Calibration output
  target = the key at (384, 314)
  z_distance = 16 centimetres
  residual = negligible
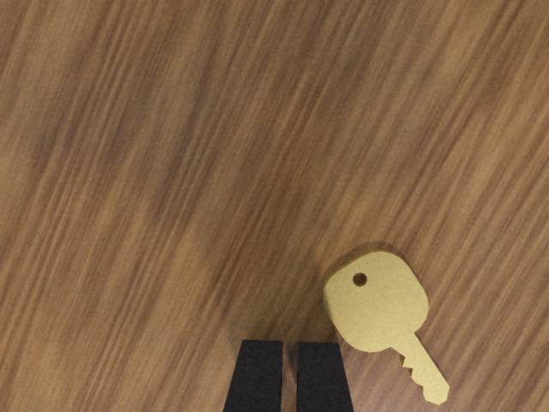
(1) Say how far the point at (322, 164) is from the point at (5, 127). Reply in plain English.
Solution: The distance from the point at (322, 164) to the point at (5, 127) is 11.3 centimetres.
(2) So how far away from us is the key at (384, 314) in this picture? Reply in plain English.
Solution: Measured from the camera, the key at (384, 314) is 16 centimetres away.
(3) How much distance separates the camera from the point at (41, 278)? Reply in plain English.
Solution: The range from the camera to the point at (41, 278) is 17.2 centimetres.
